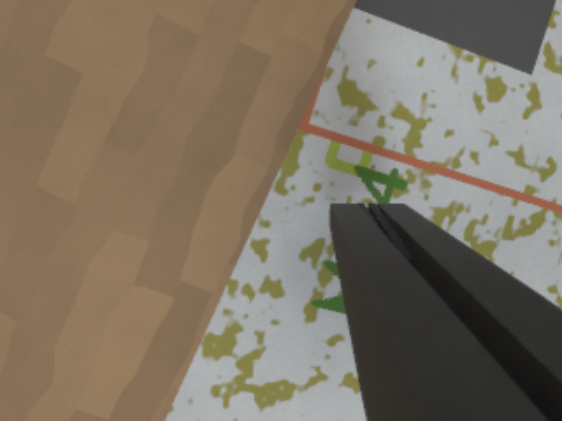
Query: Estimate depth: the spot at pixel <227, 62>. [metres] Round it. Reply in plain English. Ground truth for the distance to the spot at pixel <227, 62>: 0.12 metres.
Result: That's 0.12 metres.
